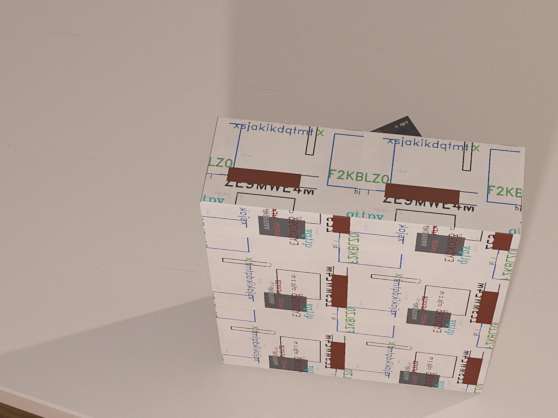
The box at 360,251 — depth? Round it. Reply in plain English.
Its depth is about 75 centimeters.

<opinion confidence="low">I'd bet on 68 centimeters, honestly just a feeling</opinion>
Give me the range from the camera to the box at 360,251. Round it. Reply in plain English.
I'd estimate 75 centimeters.

